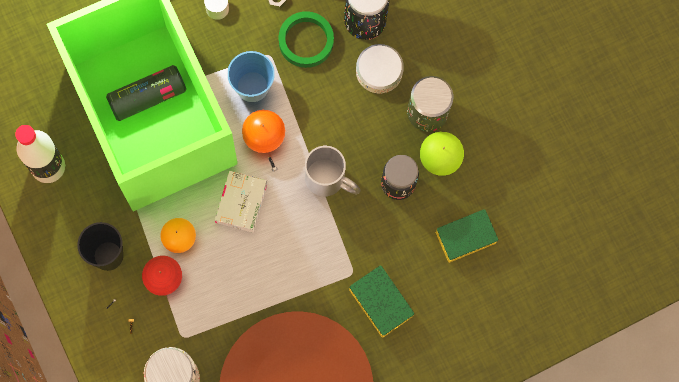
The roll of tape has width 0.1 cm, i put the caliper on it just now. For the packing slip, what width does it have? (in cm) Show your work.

0.1 cm can't be right, so I'll go by the picture.
Distance ~ 274.9 cm
Opposite edges: (279, 39), (333, 39)
Size in pixels = 333 - 279 = 54 px
Focal length ~ 1520 px
True size = distance * size in pixels / focal length = 274.9 * 54 / 1520 = 9.8 cm
